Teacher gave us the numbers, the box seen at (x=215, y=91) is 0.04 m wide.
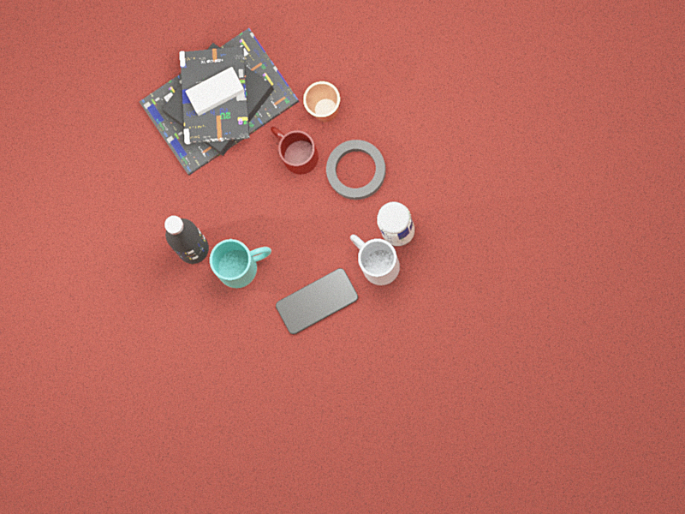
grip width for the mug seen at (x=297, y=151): 0.06 m
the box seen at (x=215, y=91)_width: 0.04 m
